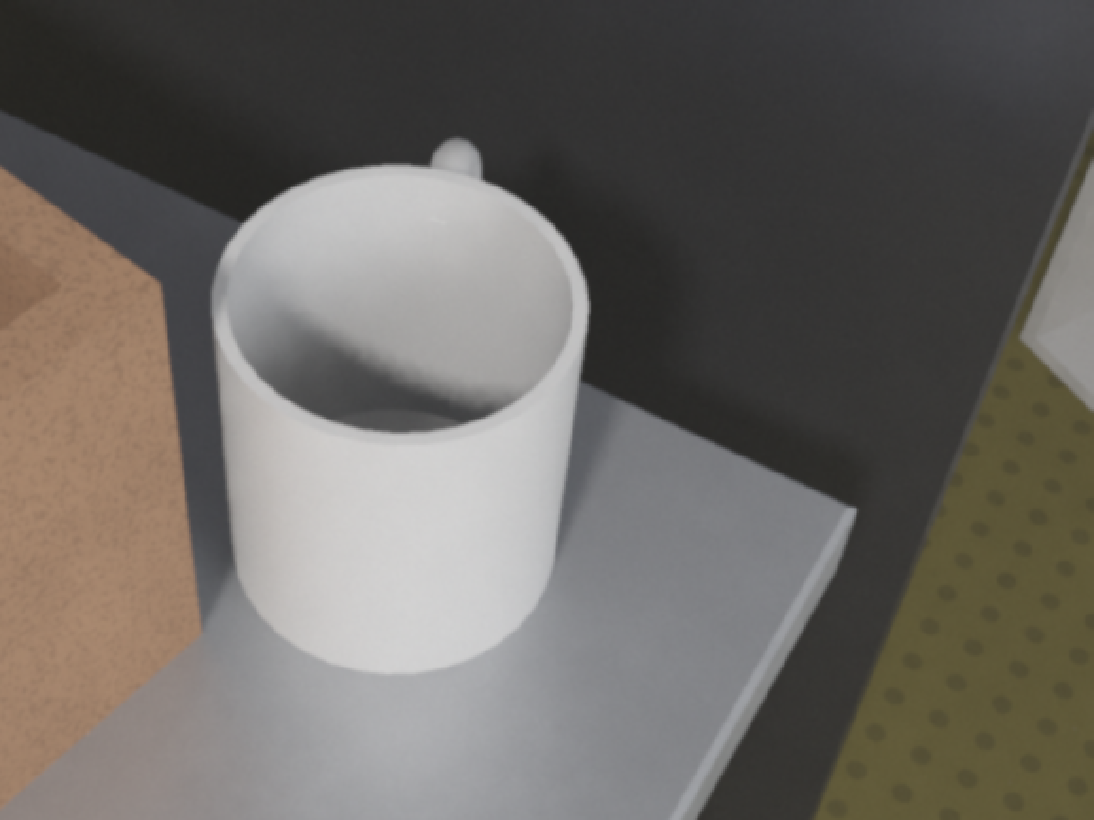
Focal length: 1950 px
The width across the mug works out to 7.5cm.
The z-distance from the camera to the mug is 47.3cm.
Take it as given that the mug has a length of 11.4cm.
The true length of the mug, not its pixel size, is 11.4cm.
